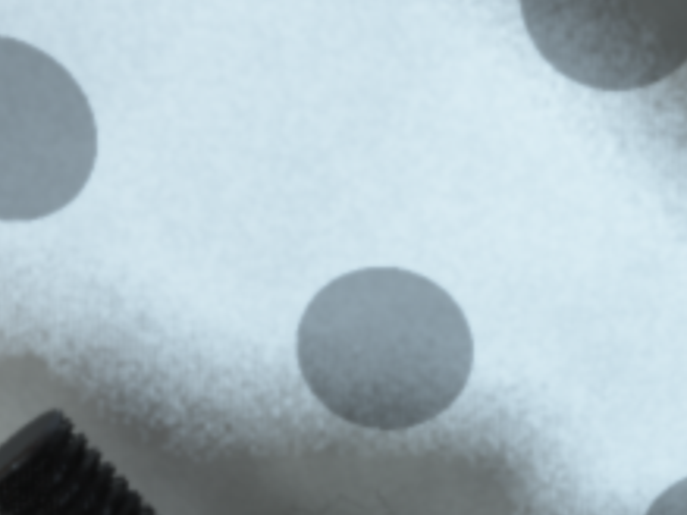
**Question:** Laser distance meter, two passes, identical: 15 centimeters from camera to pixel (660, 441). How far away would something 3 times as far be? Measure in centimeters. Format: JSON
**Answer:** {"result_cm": 45}

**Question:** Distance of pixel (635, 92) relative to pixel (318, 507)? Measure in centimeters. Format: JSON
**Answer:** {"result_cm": 5.7}

